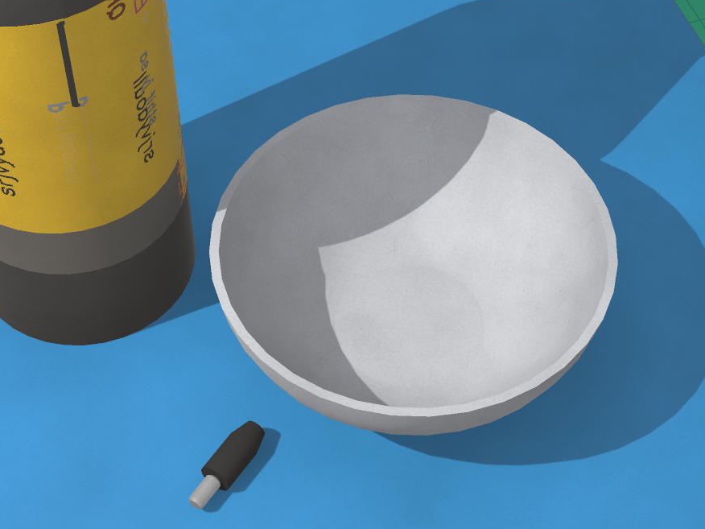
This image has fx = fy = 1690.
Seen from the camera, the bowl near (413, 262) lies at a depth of 0.592 m.
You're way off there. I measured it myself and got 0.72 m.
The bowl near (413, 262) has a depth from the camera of 0.72 m.
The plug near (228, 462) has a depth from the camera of 0.651 m.
